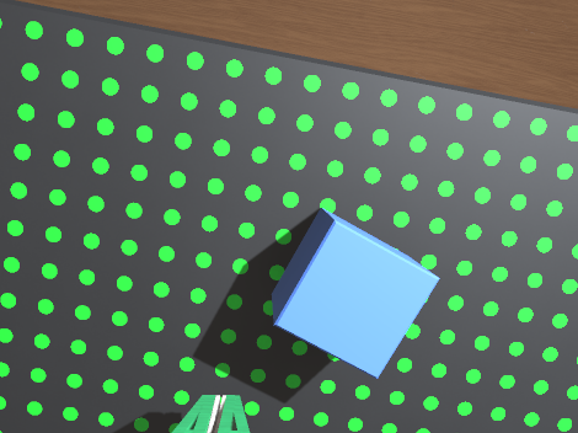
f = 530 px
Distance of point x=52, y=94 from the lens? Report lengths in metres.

Roughly 0.186 m

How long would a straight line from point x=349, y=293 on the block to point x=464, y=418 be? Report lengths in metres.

Roughly 0.091 m

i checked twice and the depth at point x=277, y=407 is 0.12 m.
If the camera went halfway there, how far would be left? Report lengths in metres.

0.06 m

